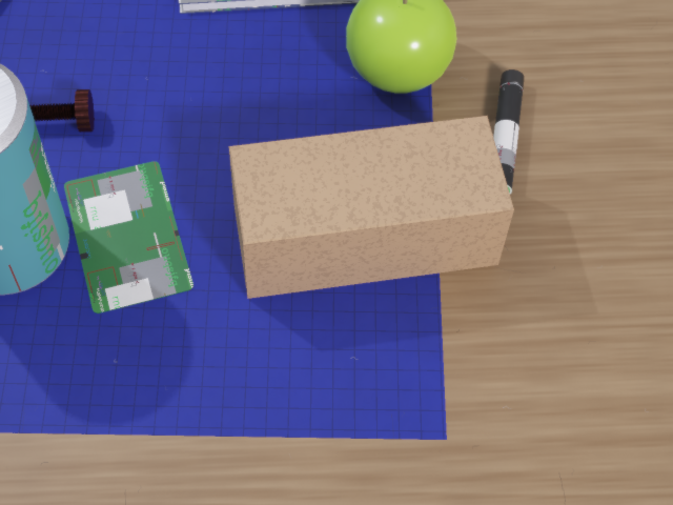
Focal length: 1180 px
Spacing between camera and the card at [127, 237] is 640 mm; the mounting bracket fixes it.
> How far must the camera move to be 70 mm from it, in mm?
570 mm
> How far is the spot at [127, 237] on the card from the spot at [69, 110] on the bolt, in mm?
about 84 mm
